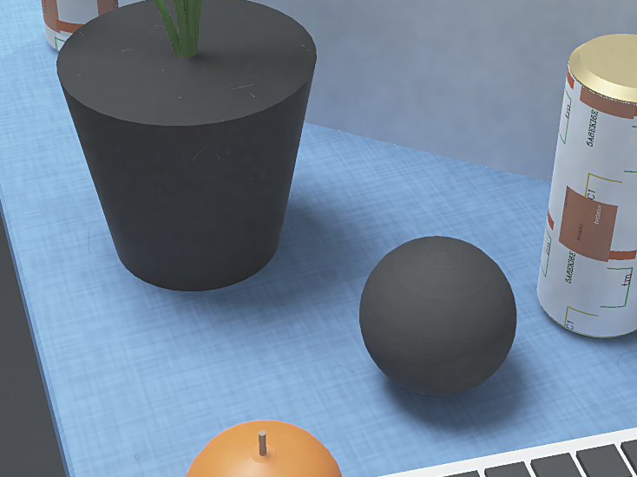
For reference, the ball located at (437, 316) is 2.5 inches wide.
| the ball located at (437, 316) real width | 2.5 inches |
